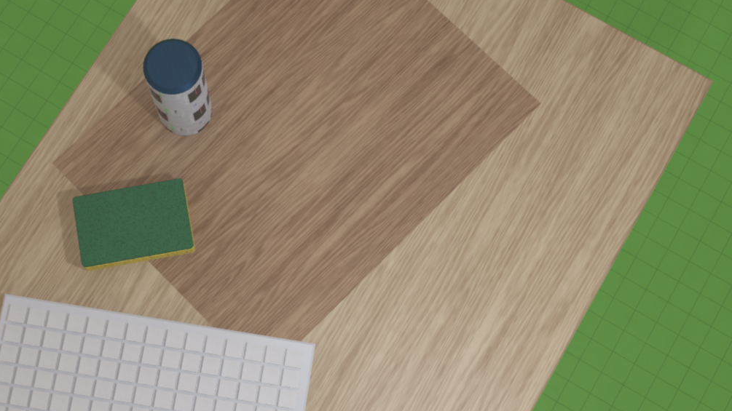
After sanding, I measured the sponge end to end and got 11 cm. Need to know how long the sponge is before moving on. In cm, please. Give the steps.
Actual span = 11.0 cm (given)
Answer: 11.0 cm
